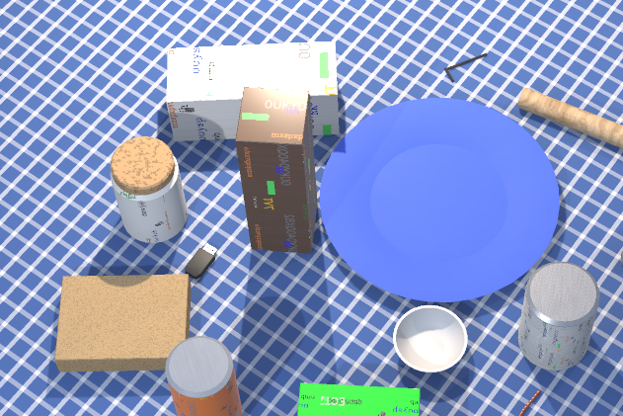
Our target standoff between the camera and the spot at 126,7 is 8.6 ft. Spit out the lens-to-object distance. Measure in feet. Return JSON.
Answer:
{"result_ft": 6.2}
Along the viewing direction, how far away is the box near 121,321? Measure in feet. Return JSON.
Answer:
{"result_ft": 5.4}
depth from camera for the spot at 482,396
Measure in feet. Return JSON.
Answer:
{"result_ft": 5.3}
